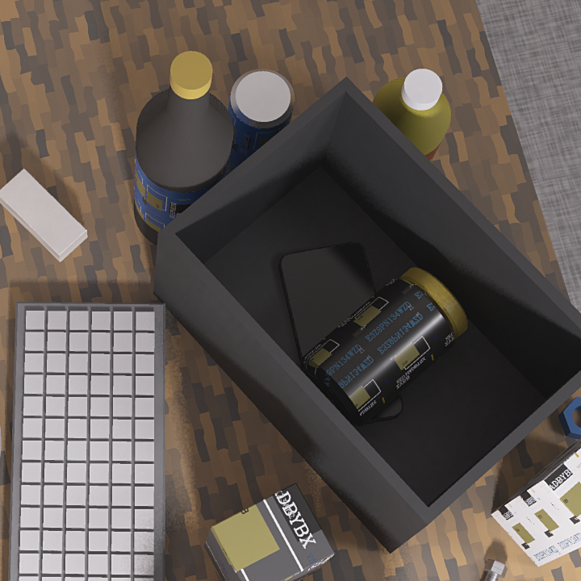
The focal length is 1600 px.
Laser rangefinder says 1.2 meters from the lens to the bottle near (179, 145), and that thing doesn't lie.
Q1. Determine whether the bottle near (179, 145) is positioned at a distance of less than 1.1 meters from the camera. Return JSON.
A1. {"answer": false}

